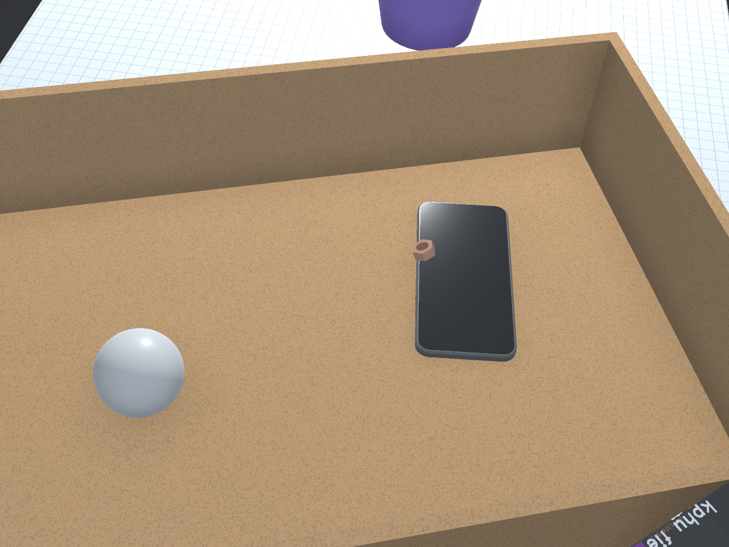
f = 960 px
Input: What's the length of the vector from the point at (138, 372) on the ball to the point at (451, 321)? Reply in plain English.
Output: That's roughly 23.6 cm.
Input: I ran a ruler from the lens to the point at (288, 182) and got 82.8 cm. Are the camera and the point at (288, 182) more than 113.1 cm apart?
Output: no
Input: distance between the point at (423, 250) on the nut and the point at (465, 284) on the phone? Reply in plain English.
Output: 4.2 cm
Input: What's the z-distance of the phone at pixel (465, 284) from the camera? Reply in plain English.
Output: 75.1 cm from the camera.
